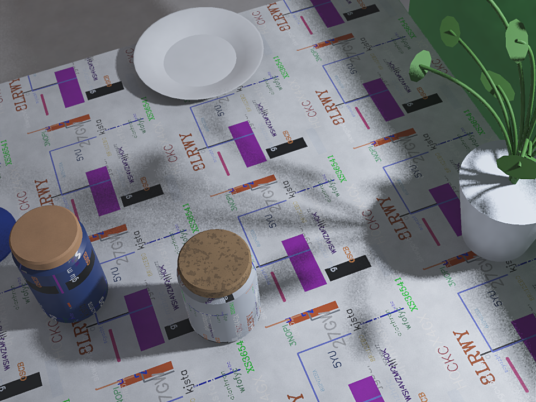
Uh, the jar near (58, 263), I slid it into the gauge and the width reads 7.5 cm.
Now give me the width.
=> The stated value is 7.5 cm.
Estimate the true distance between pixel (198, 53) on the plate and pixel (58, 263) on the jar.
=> Straight line: 43.9 cm.
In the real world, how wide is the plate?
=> 17.9 cm wide.
